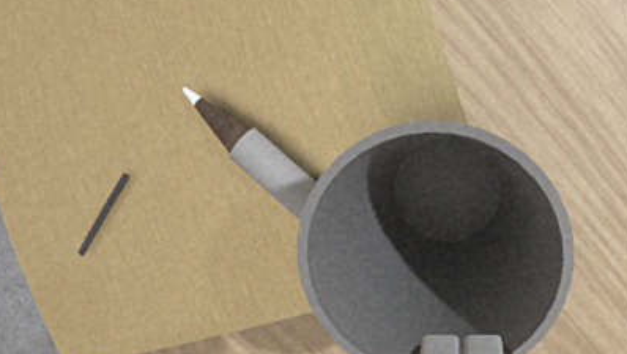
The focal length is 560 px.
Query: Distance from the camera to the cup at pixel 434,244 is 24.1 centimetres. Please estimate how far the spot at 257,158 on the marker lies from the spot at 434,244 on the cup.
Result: 8.7 centimetres
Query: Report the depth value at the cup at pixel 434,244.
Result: 24.1 centimetres
